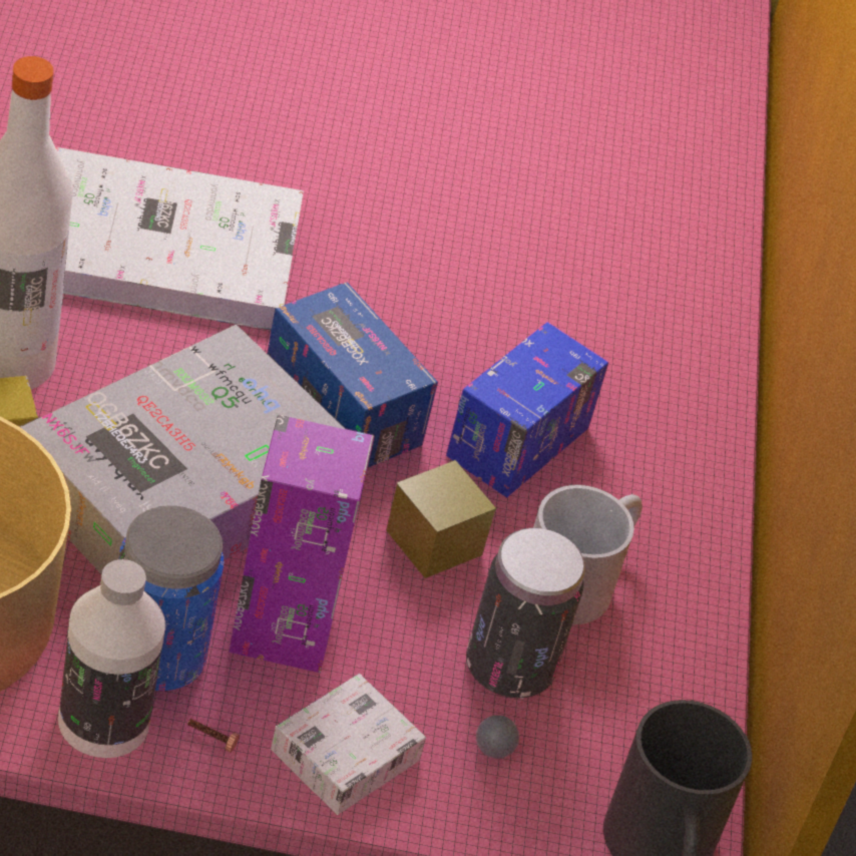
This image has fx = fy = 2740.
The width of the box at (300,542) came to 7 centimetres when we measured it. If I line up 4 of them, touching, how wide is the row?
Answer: 28 centimetres.
